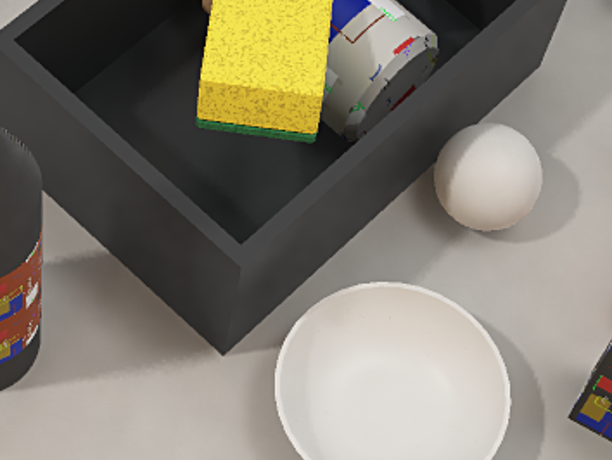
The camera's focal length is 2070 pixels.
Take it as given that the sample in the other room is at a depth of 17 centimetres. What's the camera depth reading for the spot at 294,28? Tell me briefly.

Approximately 118.9 centimetres.

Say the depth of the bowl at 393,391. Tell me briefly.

About 123.6 centimetres.

